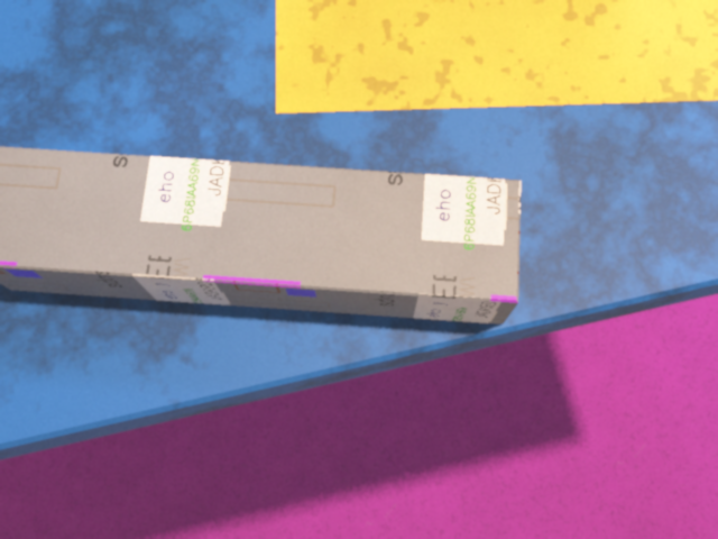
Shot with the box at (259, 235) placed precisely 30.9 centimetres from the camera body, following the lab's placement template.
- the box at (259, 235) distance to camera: 30.9 centimetres.
